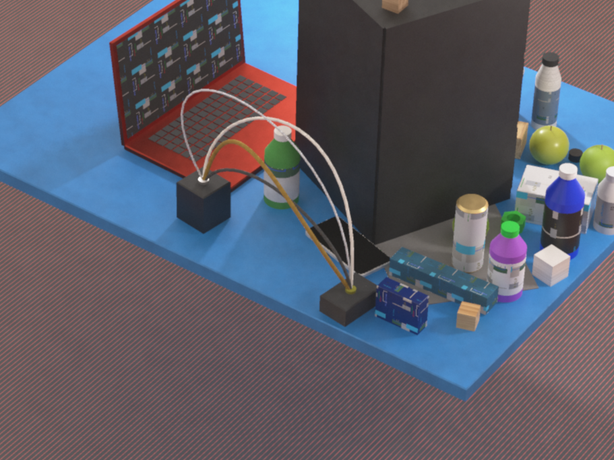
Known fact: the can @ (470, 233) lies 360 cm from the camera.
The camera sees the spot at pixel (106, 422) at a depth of 423 cm.
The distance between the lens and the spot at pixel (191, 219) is 372 cm.
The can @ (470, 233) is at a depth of 360 cm.
